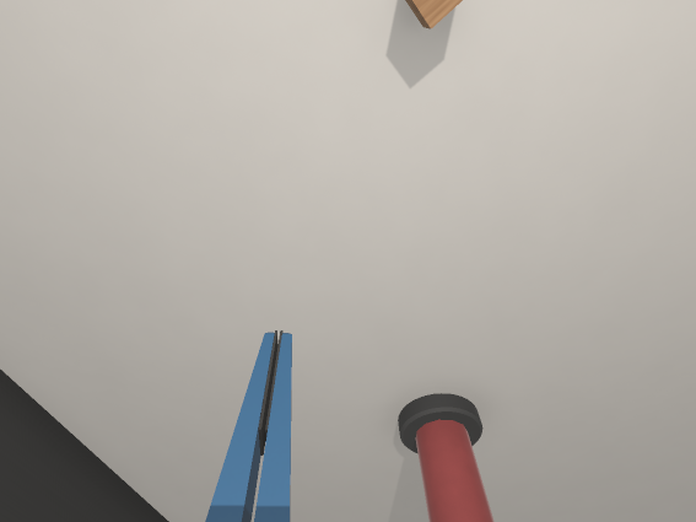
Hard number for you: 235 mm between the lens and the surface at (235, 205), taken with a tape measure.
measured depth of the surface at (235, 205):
235 mm
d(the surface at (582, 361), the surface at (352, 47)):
288 mm
